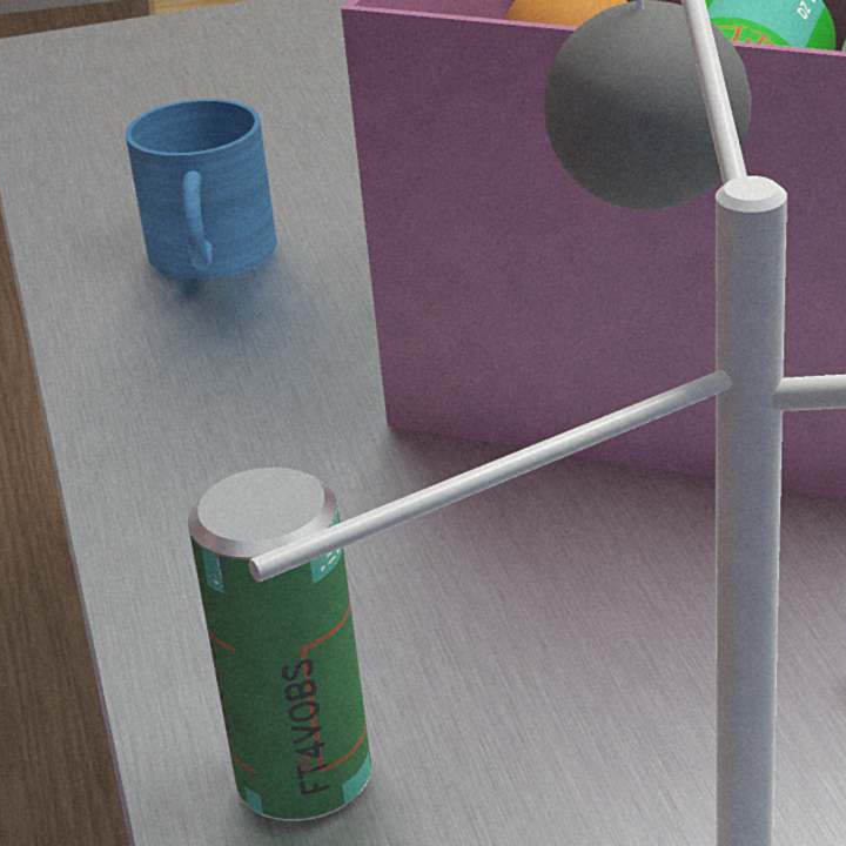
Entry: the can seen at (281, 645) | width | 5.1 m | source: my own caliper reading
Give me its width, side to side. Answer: 5.1 m can't be right. It looks like about 5.1 cm.
